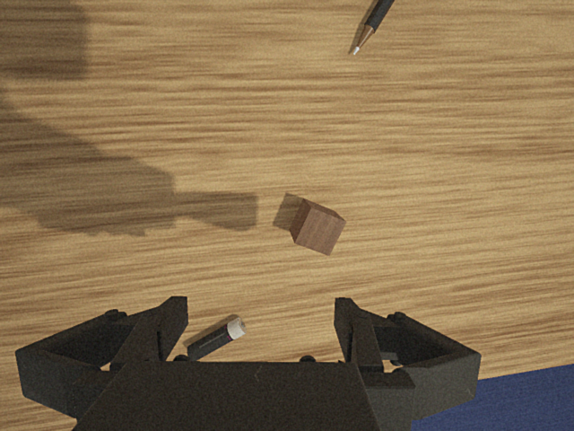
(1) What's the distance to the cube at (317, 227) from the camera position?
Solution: The distance between the lens and the cube at (317, 227) is 7.2 in.
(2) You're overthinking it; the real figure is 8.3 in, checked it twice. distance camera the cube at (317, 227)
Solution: The depth at the cube at (317, 227) is 8.3 in.
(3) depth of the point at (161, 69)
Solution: The depth at the point at (161, 69) is 7.6 in.
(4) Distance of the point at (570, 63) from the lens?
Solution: The distance between the lens and the point at (570, 63) is 9.1 in.
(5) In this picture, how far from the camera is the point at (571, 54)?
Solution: The distance between the lens and the point at (571, 54) is 9 in.
